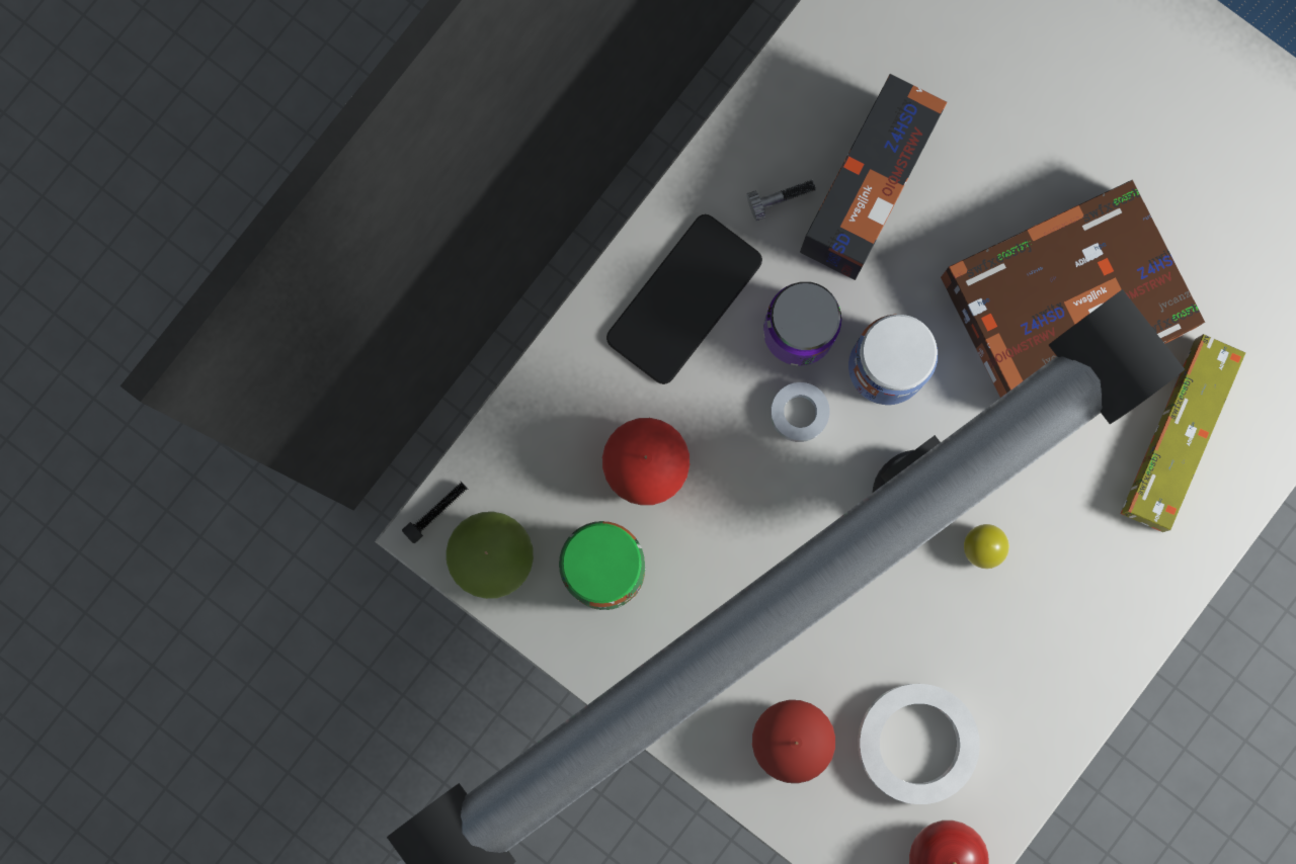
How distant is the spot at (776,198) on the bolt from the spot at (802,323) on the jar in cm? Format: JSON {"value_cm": 15}
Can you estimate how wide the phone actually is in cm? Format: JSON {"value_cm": 8}
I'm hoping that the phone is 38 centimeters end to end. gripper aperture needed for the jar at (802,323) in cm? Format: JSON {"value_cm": 7}
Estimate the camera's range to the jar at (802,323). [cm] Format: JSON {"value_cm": 204}
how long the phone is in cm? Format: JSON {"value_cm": 16}
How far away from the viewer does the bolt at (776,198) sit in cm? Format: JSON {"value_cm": 213}
